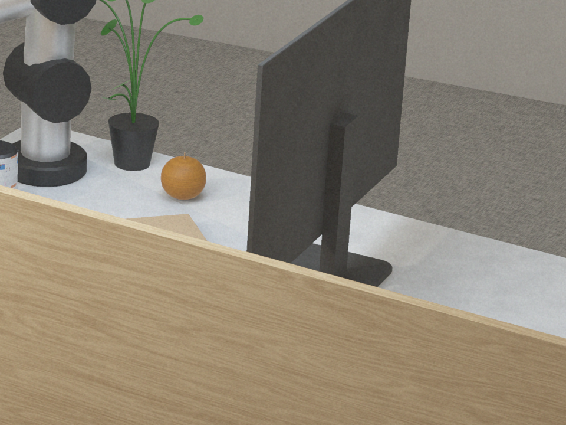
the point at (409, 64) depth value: 6.9 meters
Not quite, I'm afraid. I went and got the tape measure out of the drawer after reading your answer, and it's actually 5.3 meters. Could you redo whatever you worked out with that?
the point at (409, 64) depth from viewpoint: 5.3 meters
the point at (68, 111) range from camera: 3 meters
